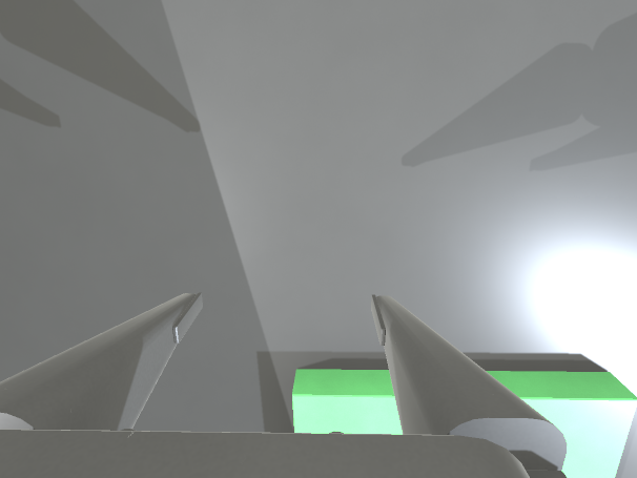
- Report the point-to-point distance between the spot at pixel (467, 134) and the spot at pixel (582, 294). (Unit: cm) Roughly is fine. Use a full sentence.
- The direct distance between the spot at pixel (467, 134) and the spot at pixel (582, 294) works out to 14 centimeters.
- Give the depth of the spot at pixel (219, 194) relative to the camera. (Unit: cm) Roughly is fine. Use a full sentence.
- The z-distance from the camera to the spot at pixel (219, 194) is 23 centimeters.
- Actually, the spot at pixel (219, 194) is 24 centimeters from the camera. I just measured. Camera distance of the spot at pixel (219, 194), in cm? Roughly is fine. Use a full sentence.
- The camera is separated from the spot at pixel (219, 194) by 24 centimeters.
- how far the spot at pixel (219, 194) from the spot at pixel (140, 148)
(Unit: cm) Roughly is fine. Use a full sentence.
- The straight-line distance between the spot at pixel (219, 194) and the spot at pixel (140, 148) is 6 centimeters.
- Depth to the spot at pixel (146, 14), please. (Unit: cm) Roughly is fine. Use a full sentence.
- Seen from the camera, the spot at pixel (146, 14) lies at a depth of 21 centimeters.
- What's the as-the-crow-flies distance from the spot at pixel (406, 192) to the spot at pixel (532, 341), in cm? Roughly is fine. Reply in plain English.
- Straight-line distance, the spot at pixel (406, 192) to the spot at pixel (532, 341): 15 centimeters.
